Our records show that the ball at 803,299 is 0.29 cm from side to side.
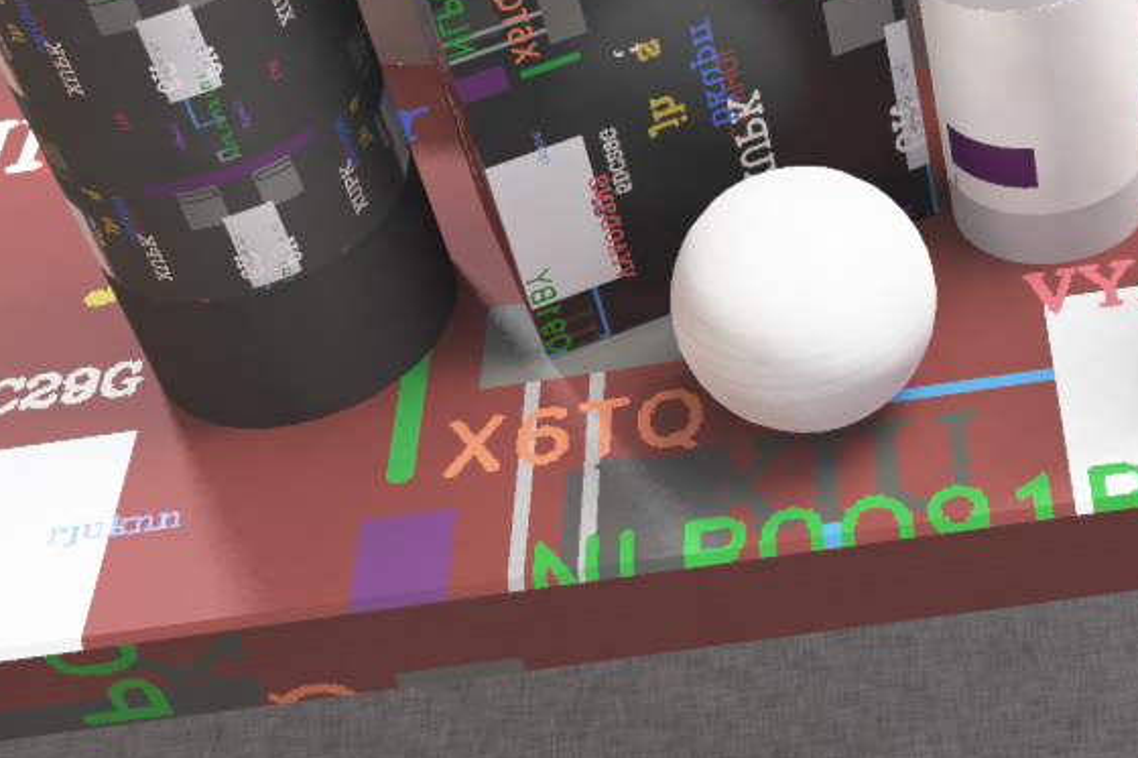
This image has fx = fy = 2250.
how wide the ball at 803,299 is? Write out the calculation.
0.29 cm can't be right, so I'll go by the picture.
Distance ≈ 46.9 cm
Opposite edges: (671, 299), (935, 299)
Size in pixels = 935 - 671 = 264 px
Real size = distance · size in pixels / focal length = 46.9 · 264 / 2250 = 5.5 cm
